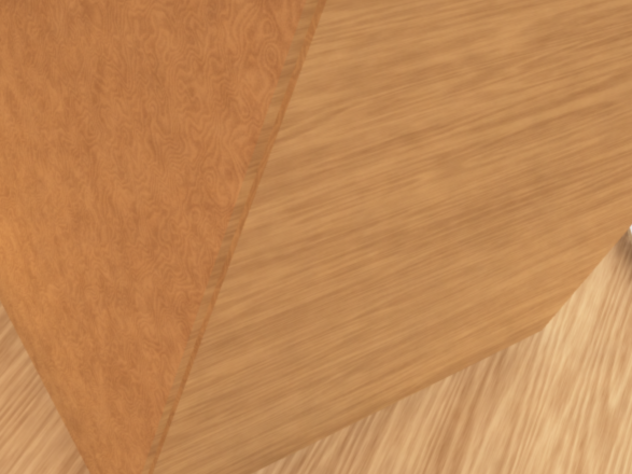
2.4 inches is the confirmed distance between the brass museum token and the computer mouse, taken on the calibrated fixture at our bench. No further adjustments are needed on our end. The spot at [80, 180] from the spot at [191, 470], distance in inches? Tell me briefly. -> Somewhere around 8.6 inches.
